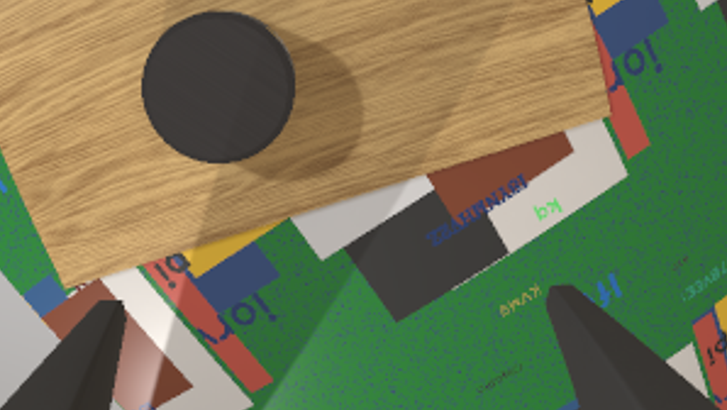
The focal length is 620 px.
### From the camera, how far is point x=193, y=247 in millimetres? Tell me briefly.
Looks like 387 mm.

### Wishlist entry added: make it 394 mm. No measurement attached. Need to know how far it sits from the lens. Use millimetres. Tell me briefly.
Estimated at 387 mm.

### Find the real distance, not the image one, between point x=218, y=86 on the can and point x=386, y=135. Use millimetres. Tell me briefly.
About 108 mm apart.

